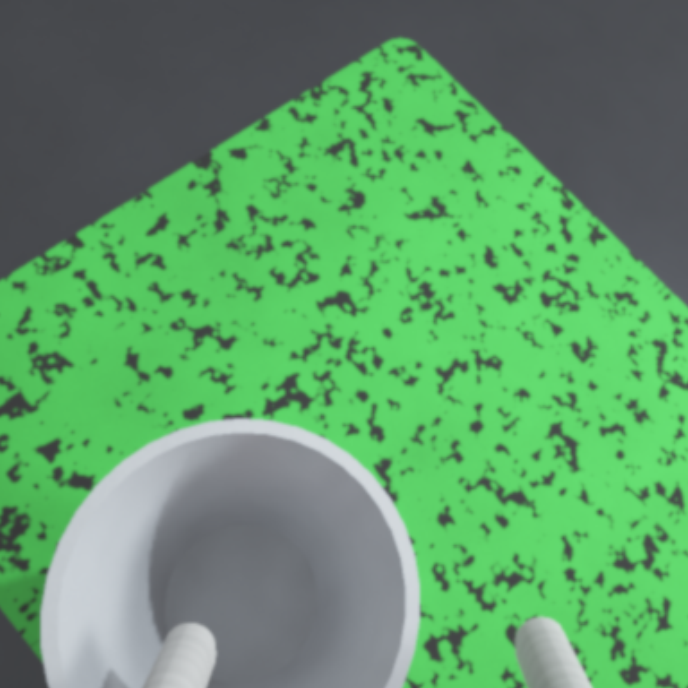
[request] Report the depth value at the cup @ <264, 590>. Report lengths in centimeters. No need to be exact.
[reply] ~22 centimetres
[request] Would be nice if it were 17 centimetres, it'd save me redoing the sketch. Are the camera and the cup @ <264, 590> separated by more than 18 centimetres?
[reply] yes
